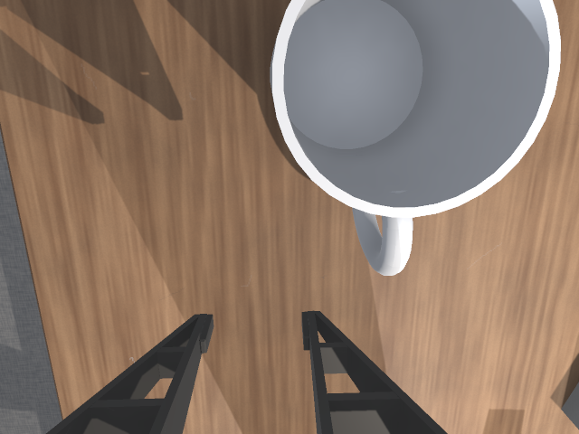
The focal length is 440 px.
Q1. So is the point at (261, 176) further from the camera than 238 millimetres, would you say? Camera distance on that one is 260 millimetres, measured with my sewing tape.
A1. Yes

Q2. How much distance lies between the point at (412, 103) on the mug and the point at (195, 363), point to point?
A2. Approx. 184 millimetres

